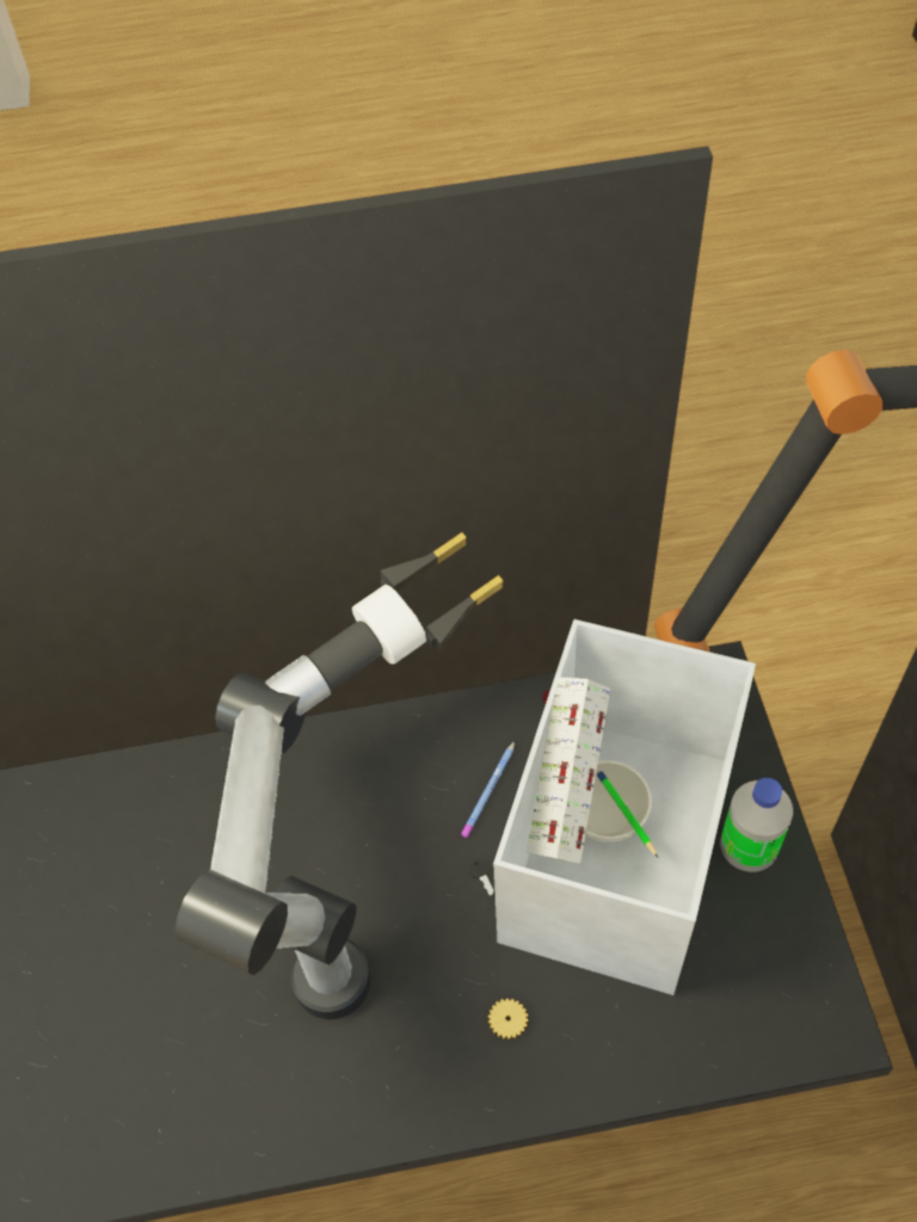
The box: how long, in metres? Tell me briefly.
Around 0.19 meters long.
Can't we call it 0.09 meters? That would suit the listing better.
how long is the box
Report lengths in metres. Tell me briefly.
Roughly 0.19 meters at its longest.
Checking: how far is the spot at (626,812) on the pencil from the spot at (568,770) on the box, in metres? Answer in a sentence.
They're about 0.17 meters apart.
